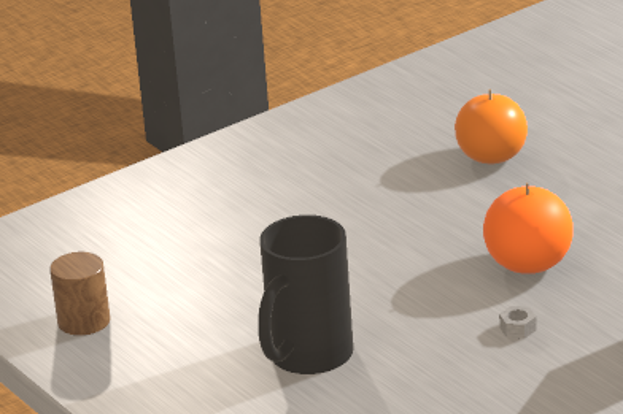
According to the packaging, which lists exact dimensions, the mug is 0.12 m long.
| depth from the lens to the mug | 1.85 m. |
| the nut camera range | 1.92 m. |
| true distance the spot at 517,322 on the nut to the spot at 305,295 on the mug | 0.17 m. |
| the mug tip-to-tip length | 0.12 m. |
